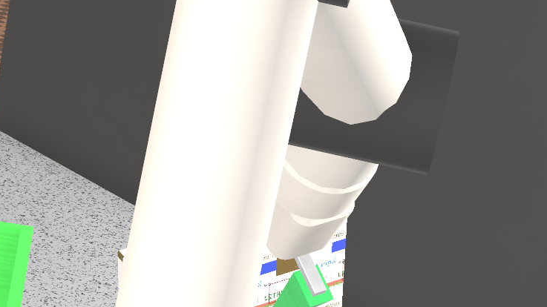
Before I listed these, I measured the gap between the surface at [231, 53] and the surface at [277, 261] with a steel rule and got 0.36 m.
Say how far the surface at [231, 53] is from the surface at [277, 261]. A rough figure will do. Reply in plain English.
It's 0.36 m, as stated.
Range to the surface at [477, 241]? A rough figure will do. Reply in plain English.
1.1 m from the camera.
